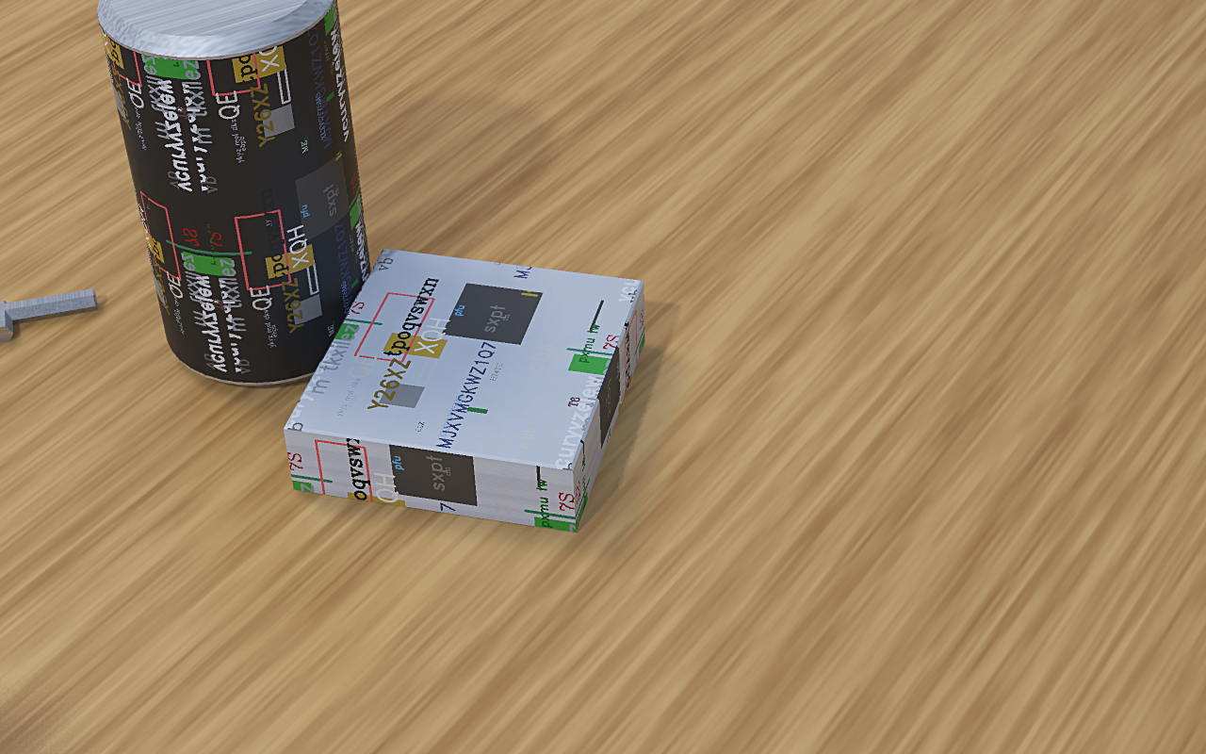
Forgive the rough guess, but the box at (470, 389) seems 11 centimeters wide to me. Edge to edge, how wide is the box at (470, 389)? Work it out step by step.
Distance ≈ 57.3 cm
Edges: (320, 362), (620, 408)
Size in pixels = √((620 − 320)² + (408 − 362)²) = 304 px
Focal length ≈ 1960 px
True size = distance × size in pixels ÷ focal length = 57.3 × 304 ÷ 1960 = 8.9 cm
